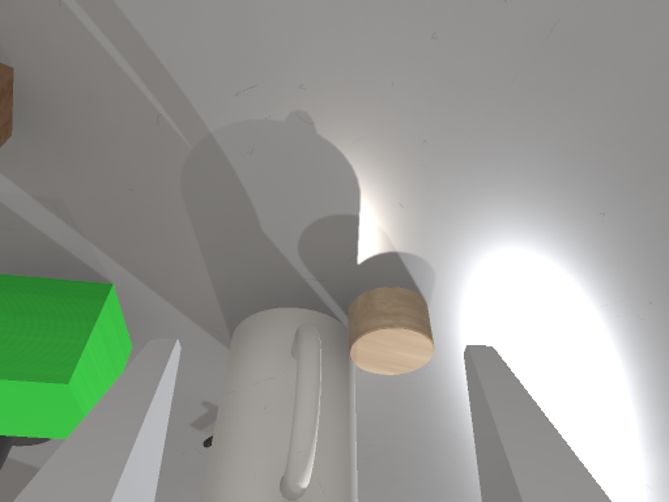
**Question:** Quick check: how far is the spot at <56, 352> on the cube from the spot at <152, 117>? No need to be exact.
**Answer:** 0.12 m

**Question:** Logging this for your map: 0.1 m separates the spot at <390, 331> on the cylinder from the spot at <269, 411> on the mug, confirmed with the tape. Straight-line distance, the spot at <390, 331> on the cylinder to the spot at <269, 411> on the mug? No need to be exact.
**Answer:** 0.1 m

